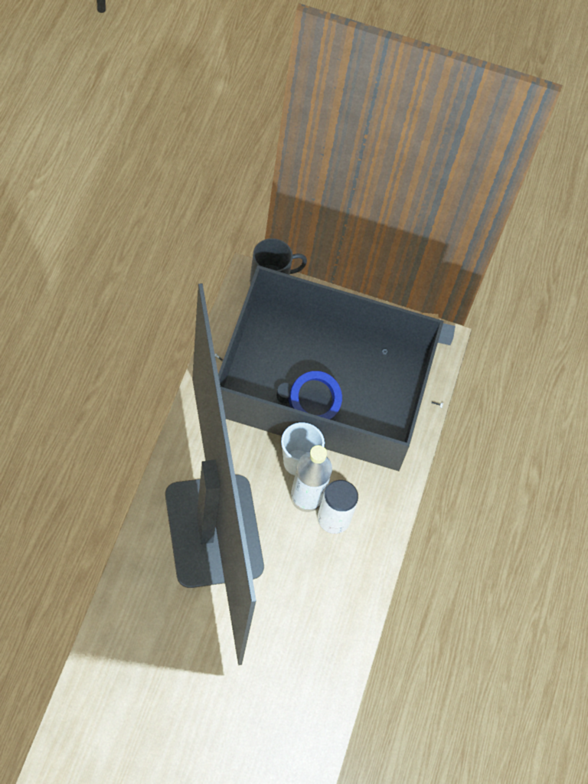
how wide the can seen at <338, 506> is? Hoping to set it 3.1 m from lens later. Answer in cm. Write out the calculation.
Depth ≈ 255.0 cm
Edges: (321, 501), (354, 512)
Apparent size = √((354 − 321)² + (512 − 501)²) = 35 px
Focal length ≈ 1340 px
True size = depth × apparent size / focal length = 255.0 × 35 / 1340 = 6.7 cm
